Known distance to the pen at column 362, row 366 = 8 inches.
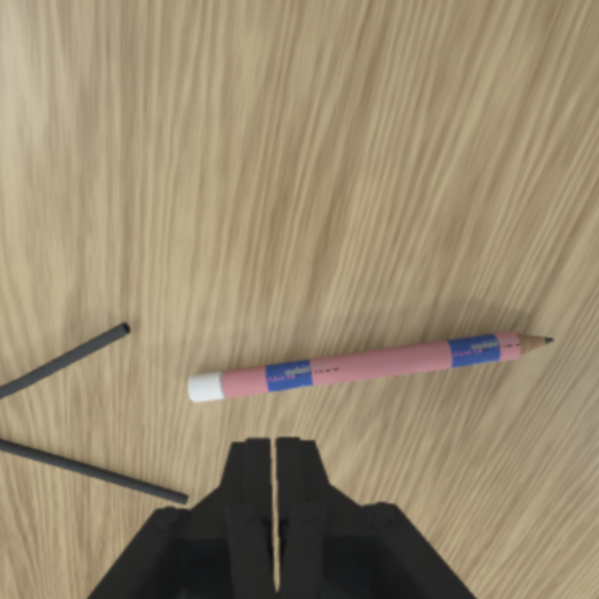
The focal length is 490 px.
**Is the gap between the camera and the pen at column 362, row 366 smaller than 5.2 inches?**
nope

